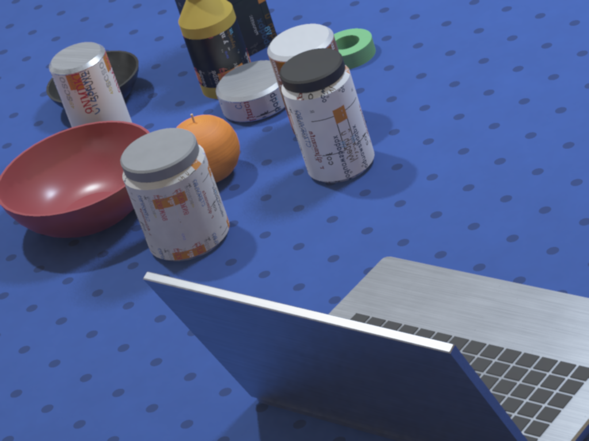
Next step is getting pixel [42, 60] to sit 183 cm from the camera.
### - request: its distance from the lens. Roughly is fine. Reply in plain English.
260 cm from the camera.

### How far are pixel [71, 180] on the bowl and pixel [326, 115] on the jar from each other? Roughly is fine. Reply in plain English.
Roughly 34 cm in a straight line.

